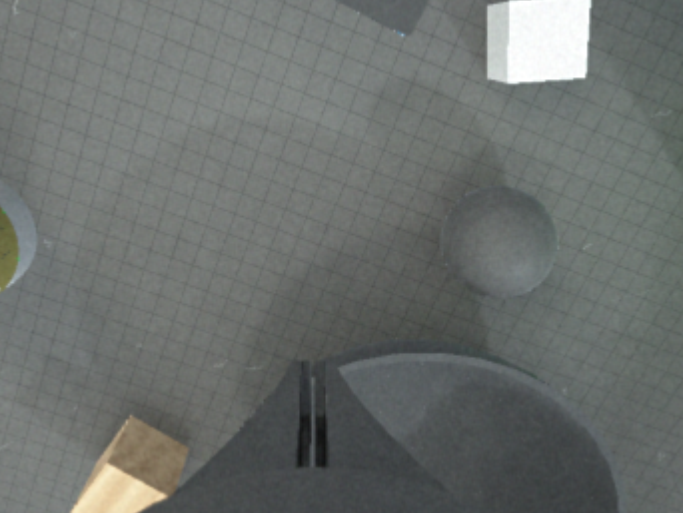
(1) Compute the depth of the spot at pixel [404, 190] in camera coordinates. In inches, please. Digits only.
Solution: 9.2
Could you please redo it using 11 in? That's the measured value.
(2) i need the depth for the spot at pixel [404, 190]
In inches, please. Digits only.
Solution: 11
